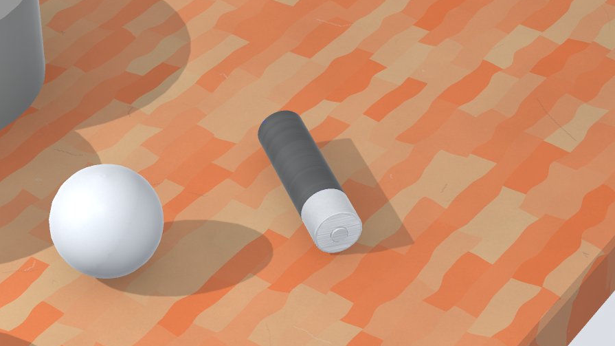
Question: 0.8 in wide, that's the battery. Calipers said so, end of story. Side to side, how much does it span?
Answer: 0.8 in

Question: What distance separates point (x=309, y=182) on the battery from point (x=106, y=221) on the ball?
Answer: 3.7 in

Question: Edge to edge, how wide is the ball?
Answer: 1.8 in

